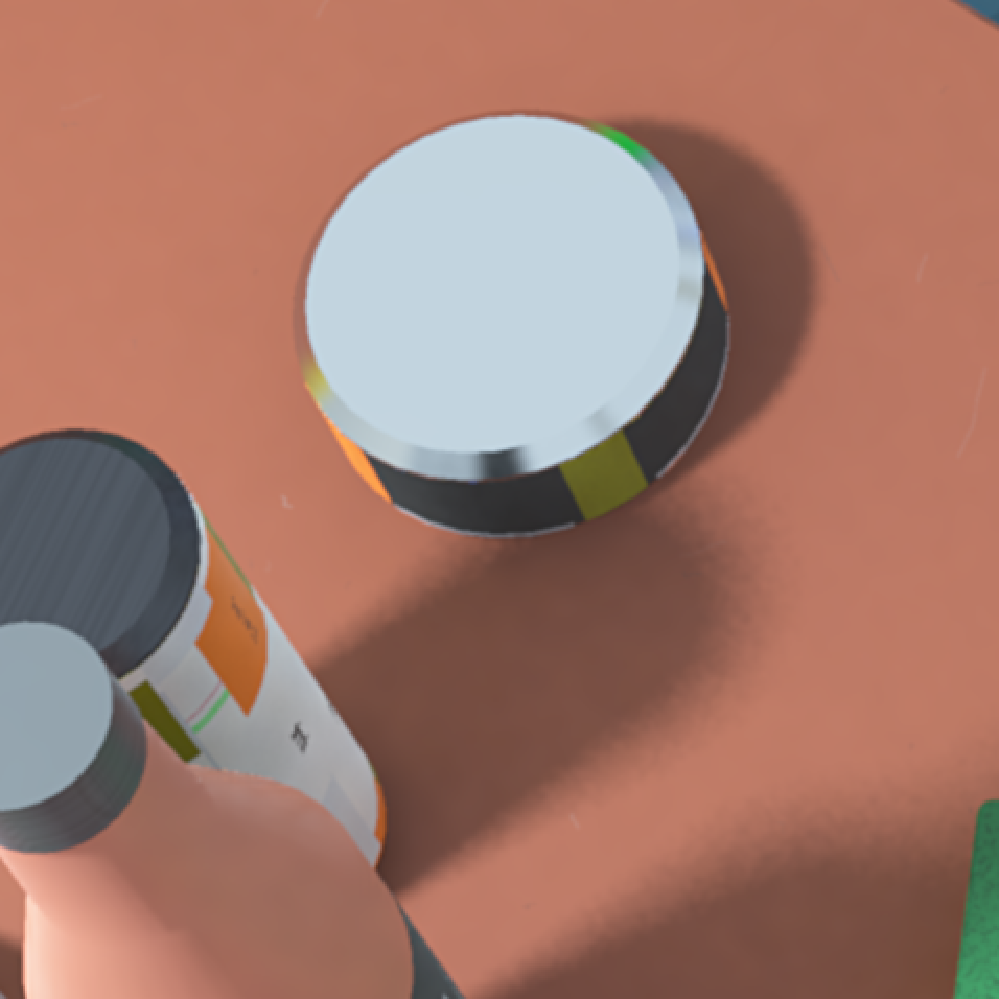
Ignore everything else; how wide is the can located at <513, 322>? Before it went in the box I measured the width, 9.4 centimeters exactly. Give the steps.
Physical size = 9.4 cm, as given
Answer: 9.4 cm
